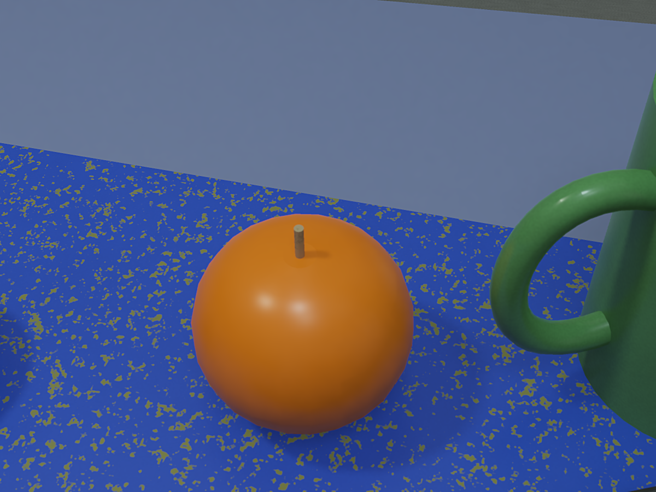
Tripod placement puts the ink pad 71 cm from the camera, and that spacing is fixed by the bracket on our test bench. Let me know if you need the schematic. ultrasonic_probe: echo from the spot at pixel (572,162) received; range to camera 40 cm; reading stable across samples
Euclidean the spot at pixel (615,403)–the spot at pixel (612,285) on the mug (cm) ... 5
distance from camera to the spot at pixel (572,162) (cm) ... 40
